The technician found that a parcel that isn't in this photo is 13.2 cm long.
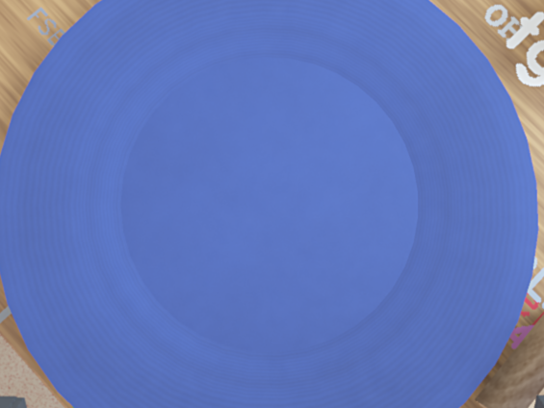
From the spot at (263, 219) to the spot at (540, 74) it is 16.1 cm.
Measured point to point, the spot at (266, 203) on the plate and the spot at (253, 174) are 1.5 cm apart.
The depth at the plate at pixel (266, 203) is 22.3 cm.
